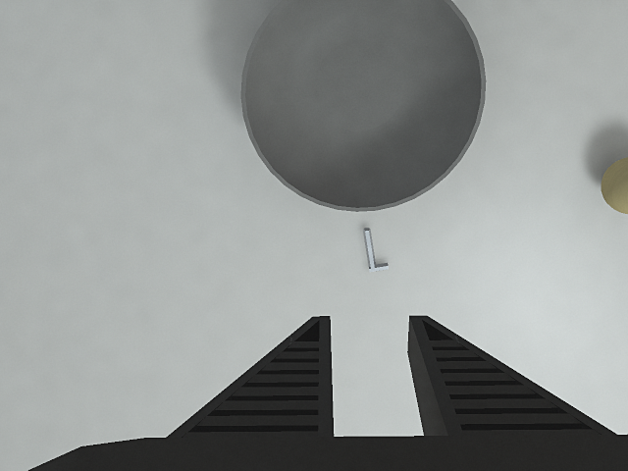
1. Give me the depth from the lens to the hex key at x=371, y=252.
493 mm
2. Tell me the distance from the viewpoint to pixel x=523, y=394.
105 mm
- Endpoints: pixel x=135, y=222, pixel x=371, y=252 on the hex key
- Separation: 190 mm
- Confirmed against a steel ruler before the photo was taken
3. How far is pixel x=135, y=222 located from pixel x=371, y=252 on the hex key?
190 mm
